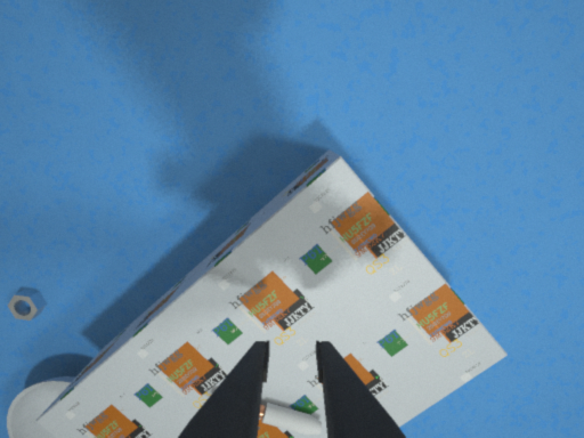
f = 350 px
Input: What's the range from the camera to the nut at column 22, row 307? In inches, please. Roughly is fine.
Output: ~10 inches
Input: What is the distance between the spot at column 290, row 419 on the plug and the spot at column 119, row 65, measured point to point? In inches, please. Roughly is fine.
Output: ~9 inches
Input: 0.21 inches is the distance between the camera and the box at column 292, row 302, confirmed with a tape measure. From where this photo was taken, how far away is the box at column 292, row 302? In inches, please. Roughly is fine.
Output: 0.21 inches can't be right. It looks like about 7 inches.
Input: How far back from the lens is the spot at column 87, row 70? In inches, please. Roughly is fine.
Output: ~9 inches
